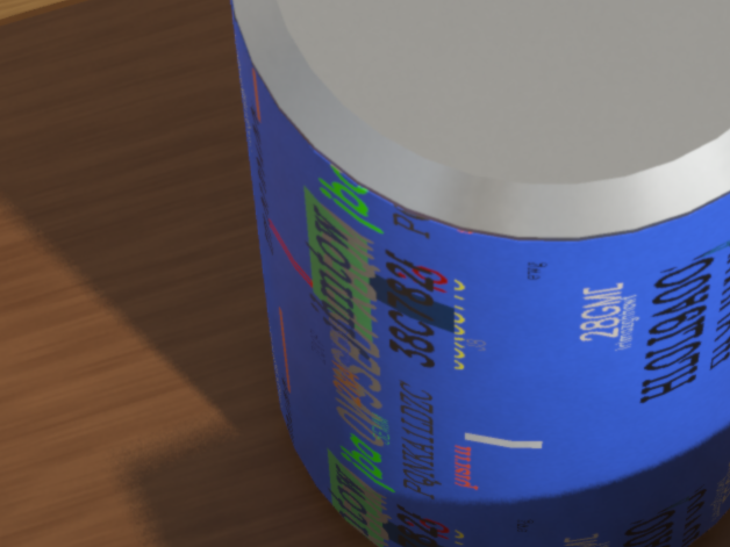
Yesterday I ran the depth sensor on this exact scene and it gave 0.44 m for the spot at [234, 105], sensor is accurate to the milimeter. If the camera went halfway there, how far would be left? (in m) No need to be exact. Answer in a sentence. Going by the figure you gave, it's 0.22 m.
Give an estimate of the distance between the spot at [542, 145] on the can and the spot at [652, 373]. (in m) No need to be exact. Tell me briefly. 0.04 m
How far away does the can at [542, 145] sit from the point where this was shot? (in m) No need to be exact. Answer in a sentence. It's 0.33 m away.
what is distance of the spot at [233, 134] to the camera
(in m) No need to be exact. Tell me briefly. 0.44 m.
